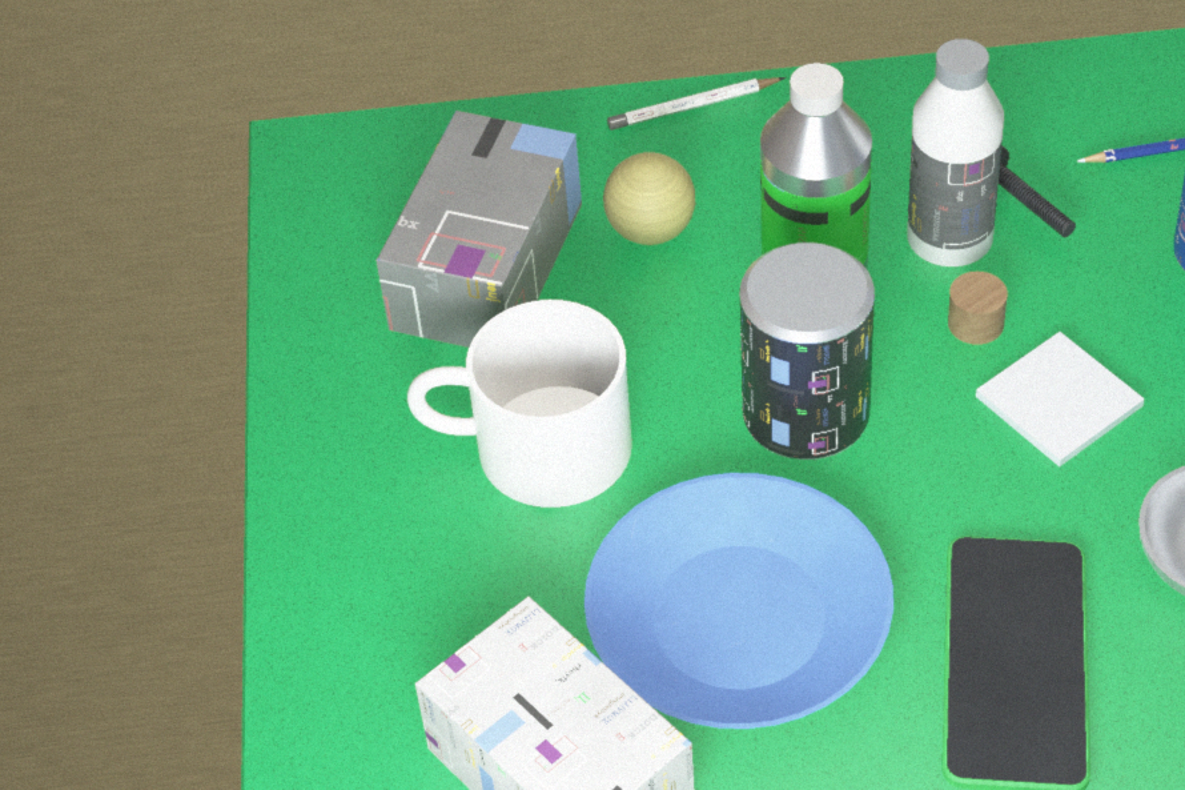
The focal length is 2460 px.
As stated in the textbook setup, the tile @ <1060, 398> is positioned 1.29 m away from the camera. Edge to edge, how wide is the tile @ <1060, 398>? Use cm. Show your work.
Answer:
Depth = 129.0 cm, as given
Opposite edges: (1018, 362), (1102, 433)
Size in pixels = √((1102 - 1018)² + (433 - 362)²) = 110 px
True size = depth · size in pixels / focal length = 129.0 · 110 / 2460 = 5.8 cm
